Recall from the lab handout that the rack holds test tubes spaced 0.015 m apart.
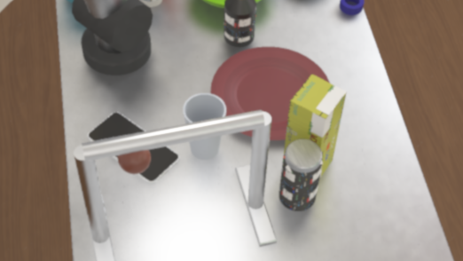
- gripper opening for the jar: 0.06 m.
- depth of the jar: 1.35 m.
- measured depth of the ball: 1.2 m.
